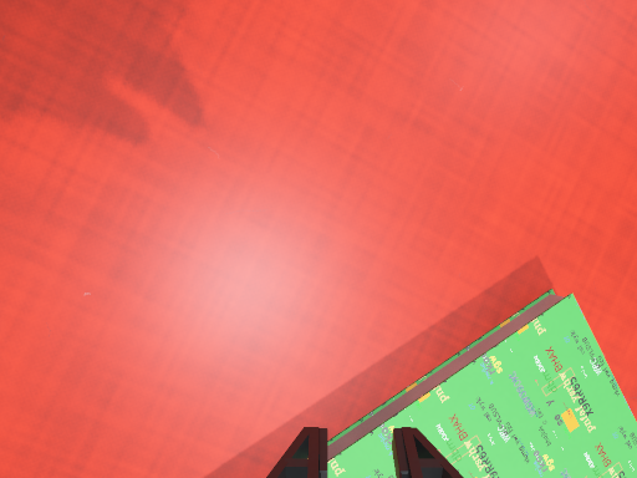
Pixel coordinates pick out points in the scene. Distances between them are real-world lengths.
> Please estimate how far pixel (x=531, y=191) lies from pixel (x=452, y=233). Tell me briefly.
approx 4.3 cm
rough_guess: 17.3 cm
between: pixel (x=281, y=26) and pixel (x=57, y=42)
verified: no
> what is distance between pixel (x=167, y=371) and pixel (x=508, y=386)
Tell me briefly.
Roughly 14.2 cm.
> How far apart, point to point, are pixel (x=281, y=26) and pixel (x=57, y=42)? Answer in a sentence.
They're about 8.5 cm apart.
